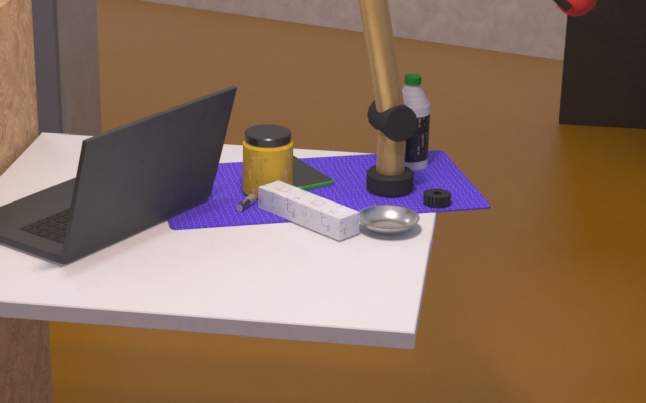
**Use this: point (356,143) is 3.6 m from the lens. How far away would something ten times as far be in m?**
36 m

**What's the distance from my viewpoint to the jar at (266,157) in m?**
1.83 m

